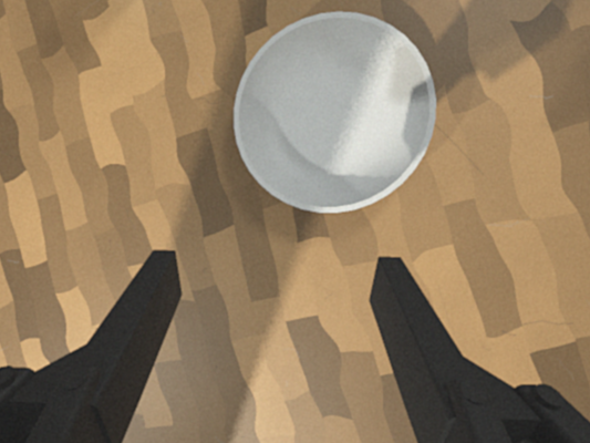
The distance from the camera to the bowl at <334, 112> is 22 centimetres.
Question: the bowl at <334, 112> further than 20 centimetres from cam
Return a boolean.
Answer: True

